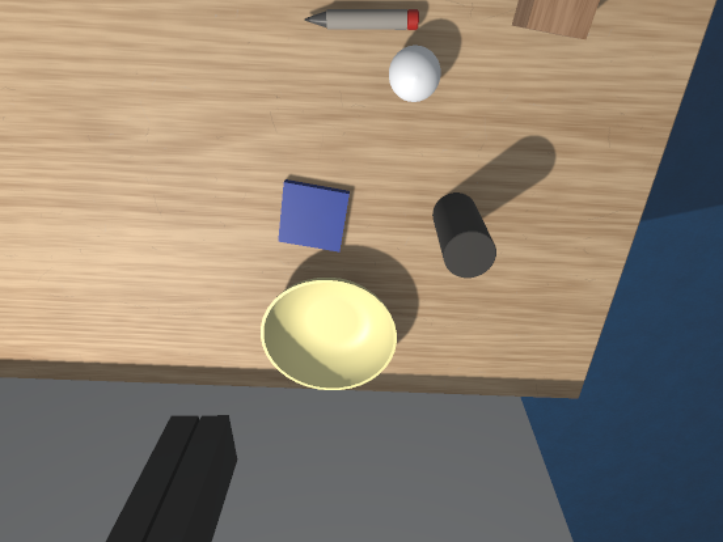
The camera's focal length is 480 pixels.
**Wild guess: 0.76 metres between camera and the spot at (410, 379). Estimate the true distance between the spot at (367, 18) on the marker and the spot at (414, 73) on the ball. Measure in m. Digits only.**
0.06

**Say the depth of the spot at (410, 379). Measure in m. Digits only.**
0.55

